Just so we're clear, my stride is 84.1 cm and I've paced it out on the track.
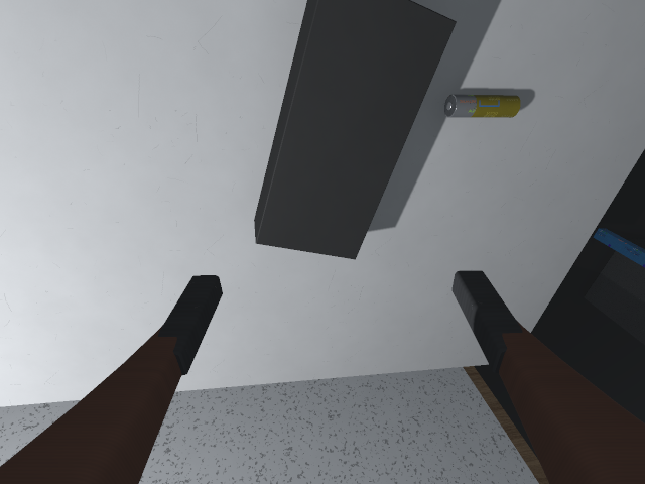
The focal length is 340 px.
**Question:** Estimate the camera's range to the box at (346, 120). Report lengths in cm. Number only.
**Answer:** 27.3

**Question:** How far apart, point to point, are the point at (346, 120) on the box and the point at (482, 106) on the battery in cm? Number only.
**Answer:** 14.5

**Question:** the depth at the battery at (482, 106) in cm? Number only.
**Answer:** 32.1

